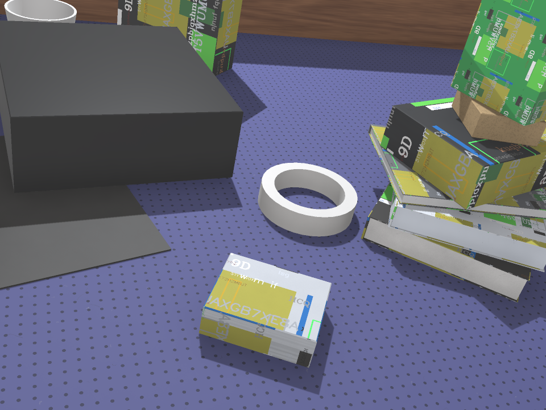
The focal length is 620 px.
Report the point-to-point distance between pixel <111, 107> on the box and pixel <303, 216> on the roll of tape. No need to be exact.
21 centimetres
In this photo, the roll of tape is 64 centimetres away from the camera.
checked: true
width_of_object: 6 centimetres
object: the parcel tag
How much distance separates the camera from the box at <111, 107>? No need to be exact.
62 centimetres
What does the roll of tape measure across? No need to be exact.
10 centimetres
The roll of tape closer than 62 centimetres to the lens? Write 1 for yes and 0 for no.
0
